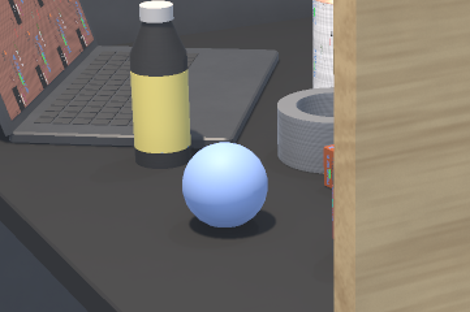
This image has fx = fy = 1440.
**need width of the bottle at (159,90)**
Just about 5 centimetres.

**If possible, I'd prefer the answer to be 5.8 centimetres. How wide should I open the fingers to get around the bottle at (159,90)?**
It's about 5 centimetres across.

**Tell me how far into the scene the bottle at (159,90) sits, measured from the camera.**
The depth is 127.5 centimetres.

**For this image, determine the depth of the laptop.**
Its depth is about 154.1 centimetres.

